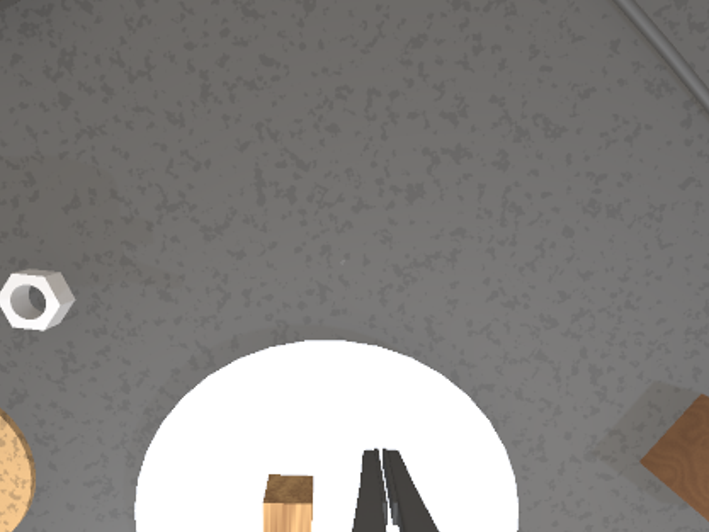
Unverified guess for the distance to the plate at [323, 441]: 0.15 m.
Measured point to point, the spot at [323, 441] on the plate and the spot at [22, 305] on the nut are 0.161 m apart.
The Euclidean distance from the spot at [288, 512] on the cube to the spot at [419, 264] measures 0.132 m.
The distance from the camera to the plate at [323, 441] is 0.237 m.
